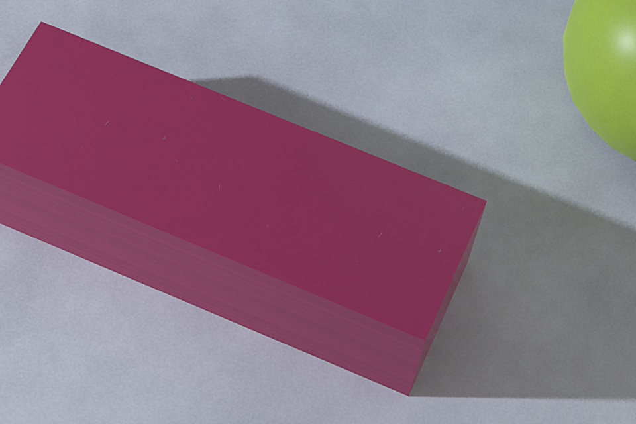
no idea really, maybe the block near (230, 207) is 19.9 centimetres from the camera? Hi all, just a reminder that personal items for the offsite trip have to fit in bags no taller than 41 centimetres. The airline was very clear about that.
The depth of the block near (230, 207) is 46.3 centimetres.
